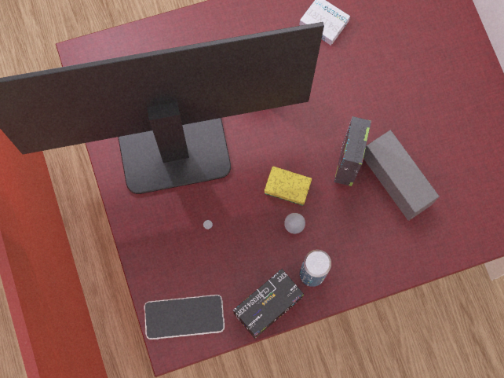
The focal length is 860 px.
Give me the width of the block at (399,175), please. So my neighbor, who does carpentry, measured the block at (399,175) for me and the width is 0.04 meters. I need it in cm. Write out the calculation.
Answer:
Physical span = 4.0 cm (given)
So the width is 4.0 cm.
